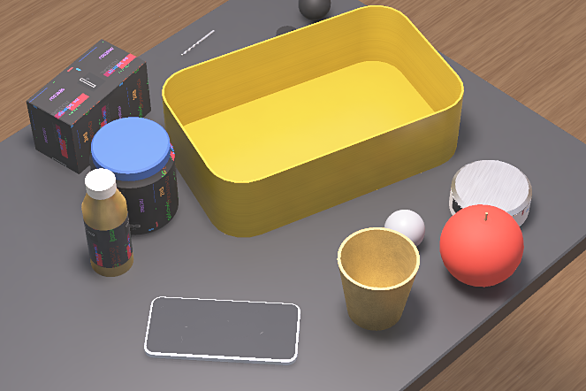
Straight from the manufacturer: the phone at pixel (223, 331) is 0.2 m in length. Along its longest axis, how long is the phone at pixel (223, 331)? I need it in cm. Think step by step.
True size = 20.0 cm (as stated)
Answer: 20.0 cm
